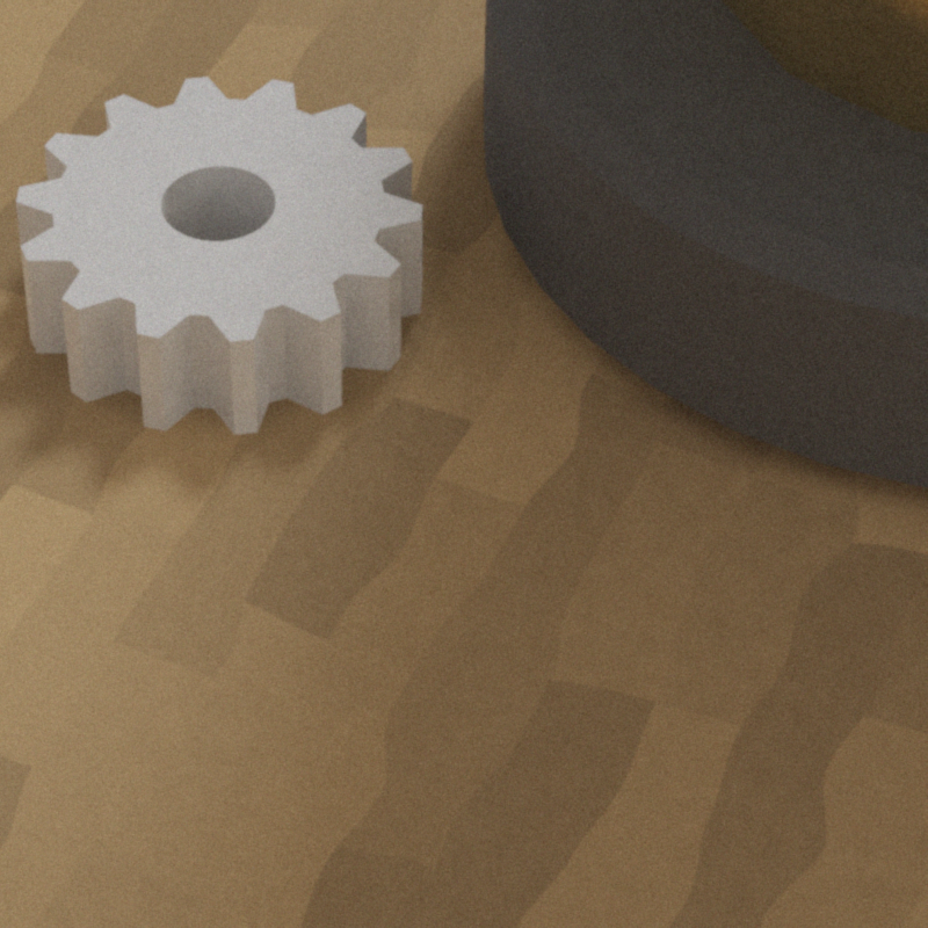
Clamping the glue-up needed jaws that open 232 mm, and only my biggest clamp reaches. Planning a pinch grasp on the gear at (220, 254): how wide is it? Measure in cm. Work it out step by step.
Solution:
Distance from the camera ≈ 41.7 cm
Opposite edges: (22, 255), (421, 255)
Size in the image = 421 − 22 = 399 px
Focal length ≈ 3230 px
Real size = distance from the camera × size in the image ÷ focal length = 41.7 × 399 ÷ 3230 = 5.2 cm
